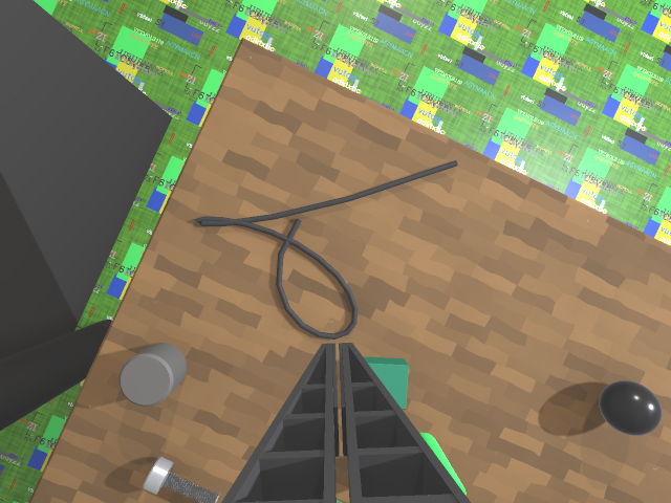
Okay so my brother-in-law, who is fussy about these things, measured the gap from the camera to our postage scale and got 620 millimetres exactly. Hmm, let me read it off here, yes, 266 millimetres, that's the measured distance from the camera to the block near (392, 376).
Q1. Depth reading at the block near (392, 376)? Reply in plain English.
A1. The distance from the camera to the block near (392, 376) is 266 millimetres.

